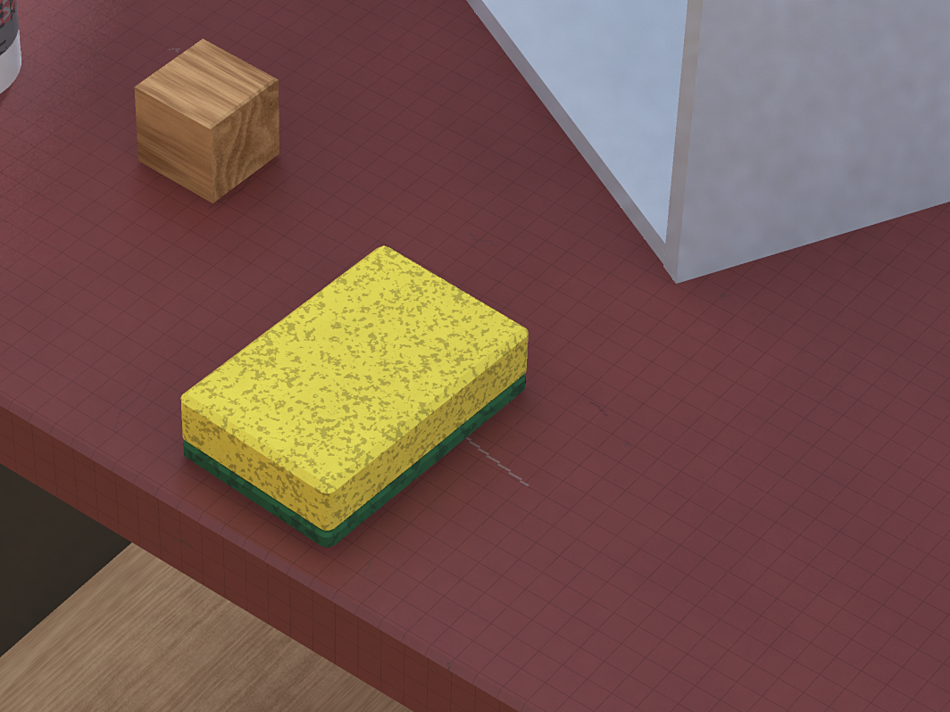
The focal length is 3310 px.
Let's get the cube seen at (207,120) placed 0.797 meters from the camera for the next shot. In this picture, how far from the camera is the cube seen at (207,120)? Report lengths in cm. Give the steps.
True size ~ 5.0 cm
Endpoints: (141, 82), (273, 157)
Apparent size = sqrt((273 - 141)**2 + (157 - 82)**2) = 152 px
Depth = focal length * true size / apparent size = 3310 * 5.0 / 152 = 108.9 cm
